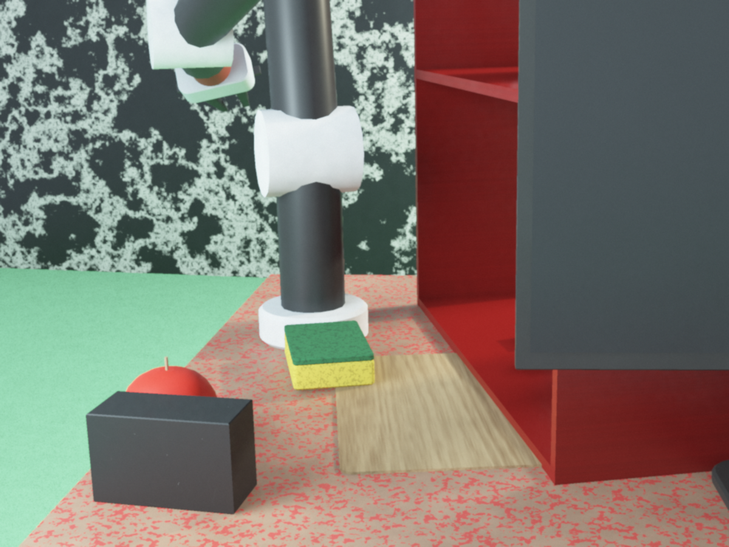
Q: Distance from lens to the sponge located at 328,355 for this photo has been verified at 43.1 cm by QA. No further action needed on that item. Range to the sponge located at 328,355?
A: 43.1 cm
